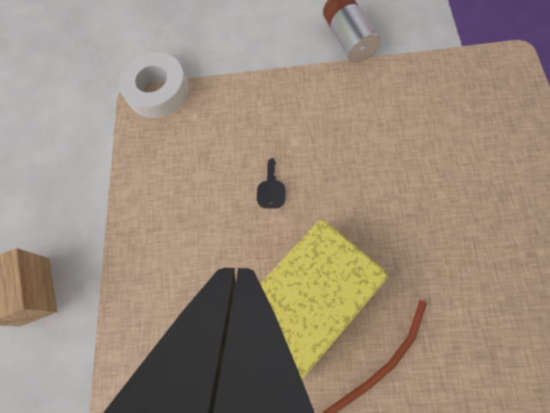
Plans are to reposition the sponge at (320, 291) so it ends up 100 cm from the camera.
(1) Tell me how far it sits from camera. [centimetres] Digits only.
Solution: 26.5
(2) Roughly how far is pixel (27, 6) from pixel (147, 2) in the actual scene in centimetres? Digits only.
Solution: 14.7
